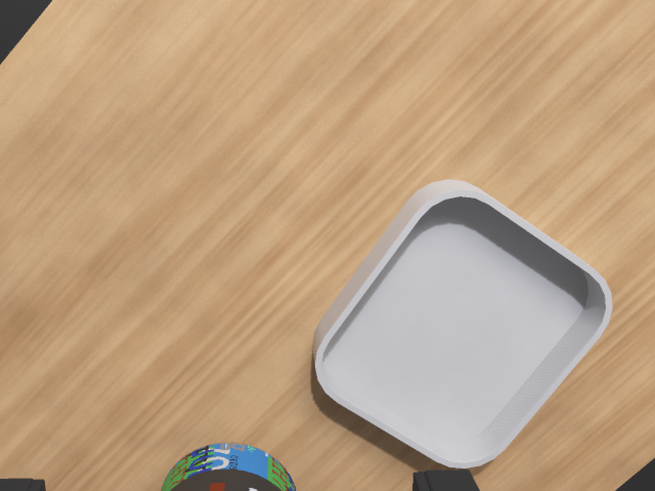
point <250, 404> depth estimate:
15.1 inches.
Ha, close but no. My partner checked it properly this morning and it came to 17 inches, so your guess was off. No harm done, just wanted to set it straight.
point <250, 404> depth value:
17 inches.
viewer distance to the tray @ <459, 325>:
16.7 inches.
